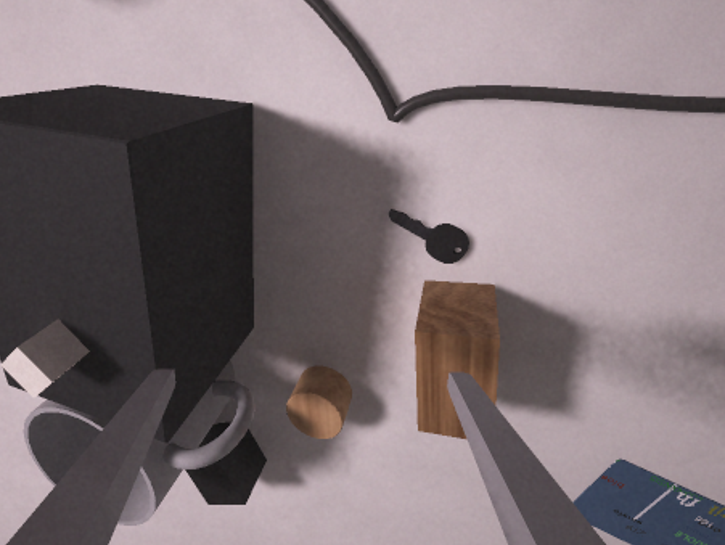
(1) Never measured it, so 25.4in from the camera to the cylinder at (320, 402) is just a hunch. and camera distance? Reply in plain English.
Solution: Approximately 10in.
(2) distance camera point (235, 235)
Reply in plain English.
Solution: 8.5in from the camera.
